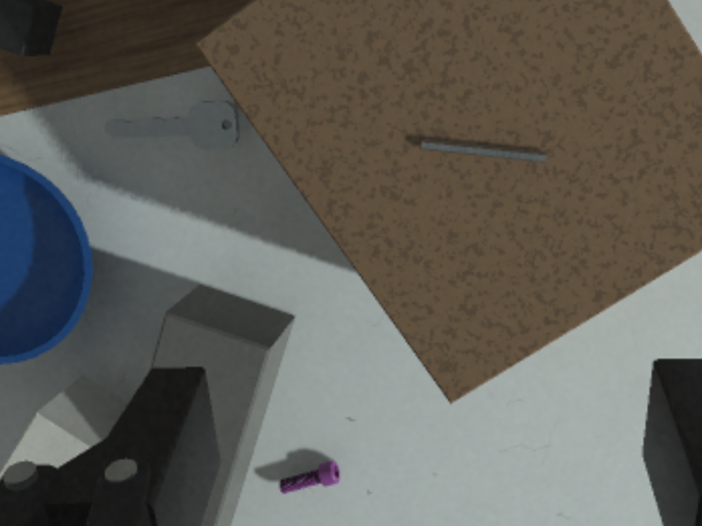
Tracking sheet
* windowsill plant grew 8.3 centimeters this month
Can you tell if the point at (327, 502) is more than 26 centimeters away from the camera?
yep
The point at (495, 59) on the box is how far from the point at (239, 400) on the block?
Taking depth into account, the point at (239, 400) on the block and the point at (495, 59) on the box are 16.1 centimeters apart.
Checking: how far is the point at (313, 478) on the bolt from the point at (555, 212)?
As the crow flies, the point at (313, 478) on the bolt to the point at (555, 212) is 17.4 centimeters.
